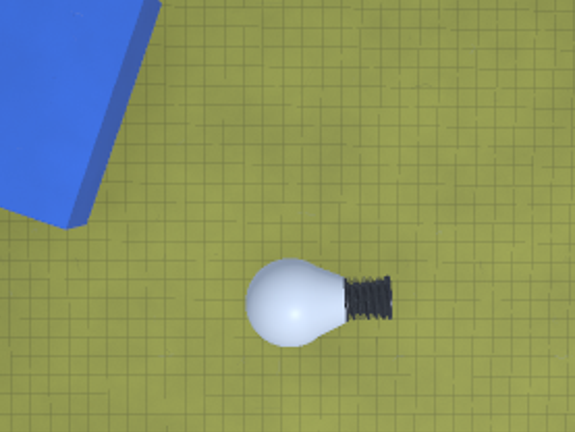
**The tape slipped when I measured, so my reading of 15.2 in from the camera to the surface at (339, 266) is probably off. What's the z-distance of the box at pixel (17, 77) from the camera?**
Around 18.1 in.

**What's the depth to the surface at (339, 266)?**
Around 19.8 in.

